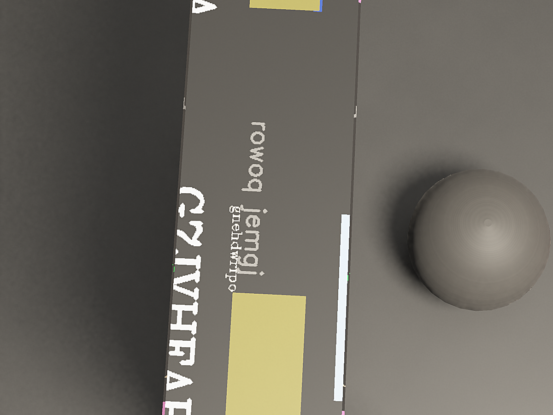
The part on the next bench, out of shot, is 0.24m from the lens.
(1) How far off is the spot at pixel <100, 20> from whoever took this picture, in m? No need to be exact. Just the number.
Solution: 0.8
